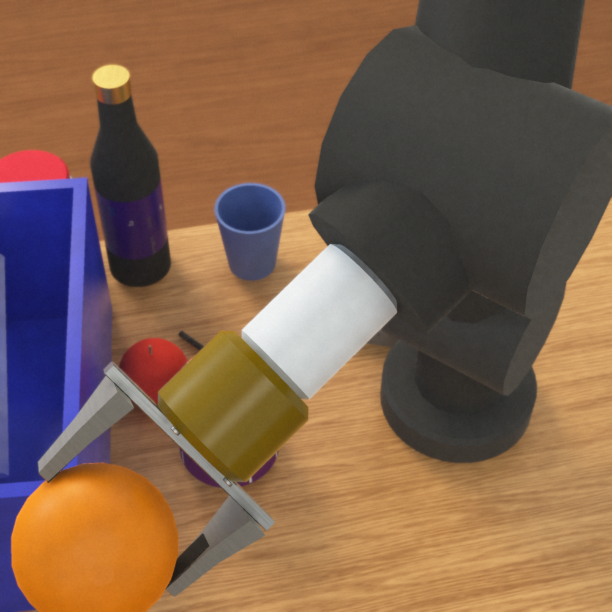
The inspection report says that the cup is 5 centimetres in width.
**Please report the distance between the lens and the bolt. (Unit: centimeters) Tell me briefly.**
That's 88 centimetres.

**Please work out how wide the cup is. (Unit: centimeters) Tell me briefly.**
5 centimetres

